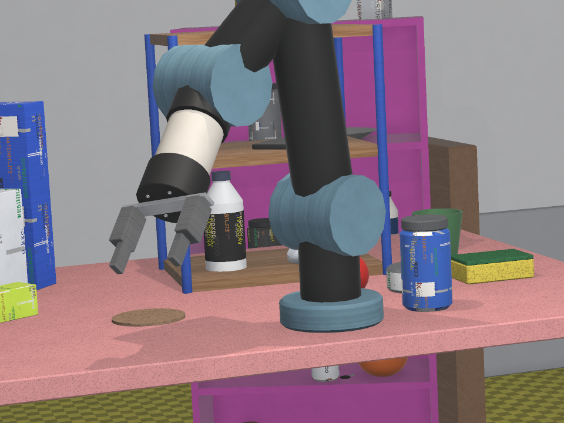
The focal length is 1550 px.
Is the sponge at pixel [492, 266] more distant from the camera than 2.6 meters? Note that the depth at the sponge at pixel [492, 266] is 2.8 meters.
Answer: yes
